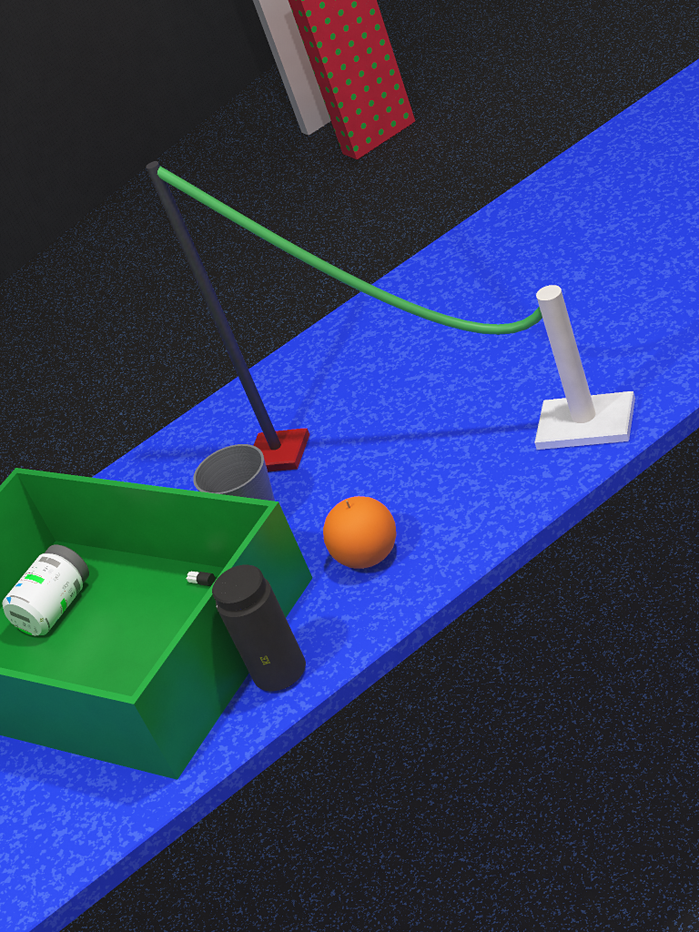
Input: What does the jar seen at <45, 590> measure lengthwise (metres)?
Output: 0.11
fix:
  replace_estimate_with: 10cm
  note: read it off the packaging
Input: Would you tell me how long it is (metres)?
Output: 0.1
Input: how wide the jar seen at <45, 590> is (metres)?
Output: 0.06
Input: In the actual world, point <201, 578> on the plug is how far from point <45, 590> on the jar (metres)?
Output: 0.17
